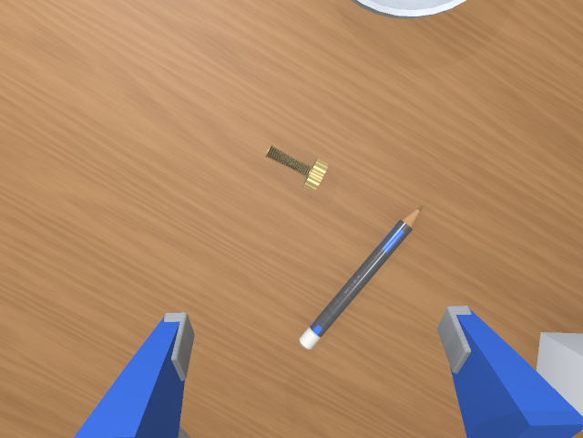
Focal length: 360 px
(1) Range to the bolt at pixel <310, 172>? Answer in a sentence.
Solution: The camera sees the bolt at pixel <310, 172> at a depth of 0.206 meters.
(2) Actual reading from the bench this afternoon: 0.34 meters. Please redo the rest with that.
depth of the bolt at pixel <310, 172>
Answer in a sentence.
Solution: Along the camera's viewing axis, the bolt at pixel <310, 172> is 0.34 meters out.
